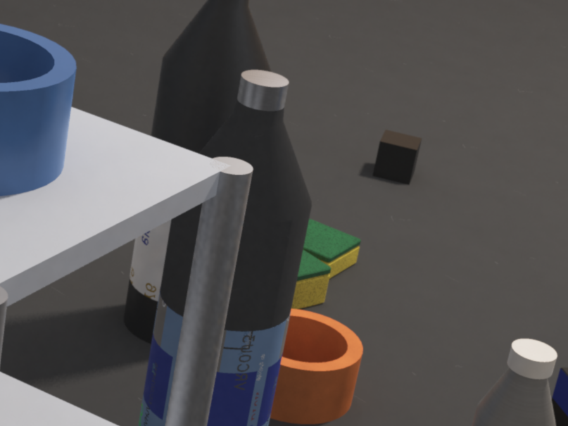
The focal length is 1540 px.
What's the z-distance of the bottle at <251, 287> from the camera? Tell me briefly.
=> 0.969 m, roughly.
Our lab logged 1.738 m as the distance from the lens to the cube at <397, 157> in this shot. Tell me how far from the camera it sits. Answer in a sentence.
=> That's given as 1.738 m.
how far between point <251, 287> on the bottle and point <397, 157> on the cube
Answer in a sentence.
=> I get 0.763 m.
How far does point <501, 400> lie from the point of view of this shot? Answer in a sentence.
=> It's 1.031 m away.
